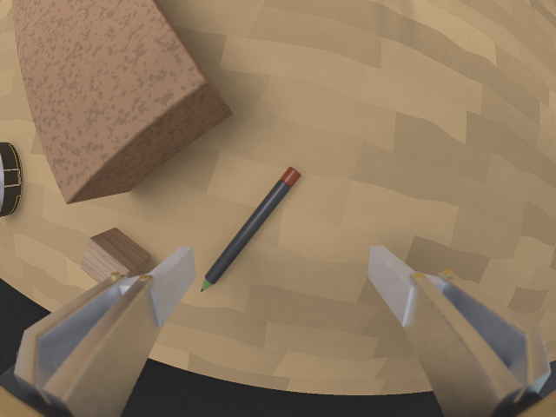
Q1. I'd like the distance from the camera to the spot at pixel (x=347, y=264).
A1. 19.9 cm

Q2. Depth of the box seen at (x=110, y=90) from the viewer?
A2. 10.5 cm

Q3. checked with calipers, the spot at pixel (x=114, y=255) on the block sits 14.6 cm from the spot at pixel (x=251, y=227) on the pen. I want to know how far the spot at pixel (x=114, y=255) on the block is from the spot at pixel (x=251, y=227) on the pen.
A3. 14.6 cm

